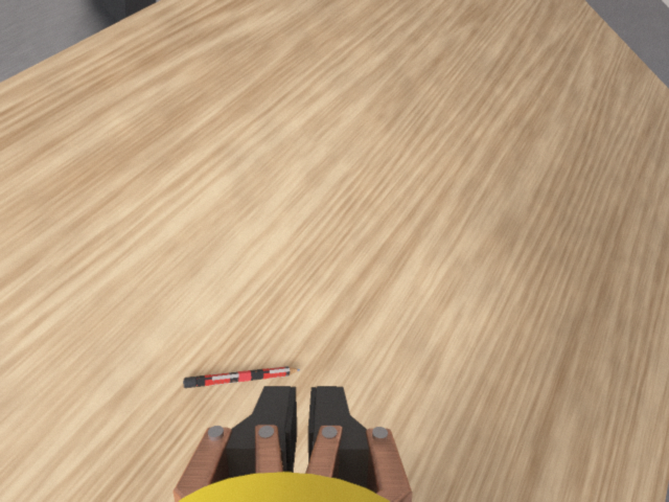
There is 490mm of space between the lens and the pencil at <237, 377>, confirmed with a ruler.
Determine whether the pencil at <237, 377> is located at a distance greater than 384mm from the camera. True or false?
True.
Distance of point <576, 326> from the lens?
The depth is 750mm.
